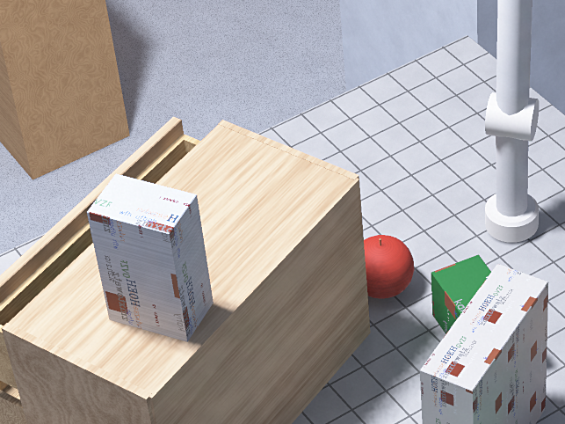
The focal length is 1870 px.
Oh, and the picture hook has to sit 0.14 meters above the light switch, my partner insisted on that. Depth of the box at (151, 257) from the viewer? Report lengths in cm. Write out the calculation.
True span ≈ 10.7 cm
Edges: (98, 266), (204, 250)
Apparent span = √((204 − 98)² + (266 − 250)²) = 107 px
Distance from the camera = focal length × true span ÷ apparent span = 1870 × 10.7 ÷ 107 = 187.0 cm
